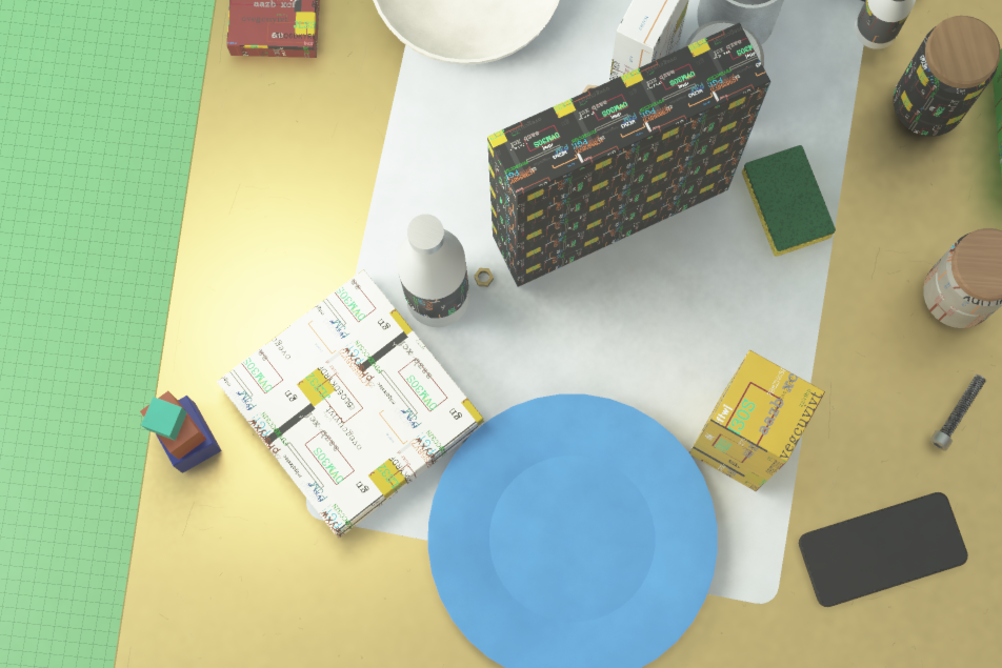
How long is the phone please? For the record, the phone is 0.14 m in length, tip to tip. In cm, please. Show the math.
True size ≈ 14.0 cm (as stated)
Answer: 14.0 cm
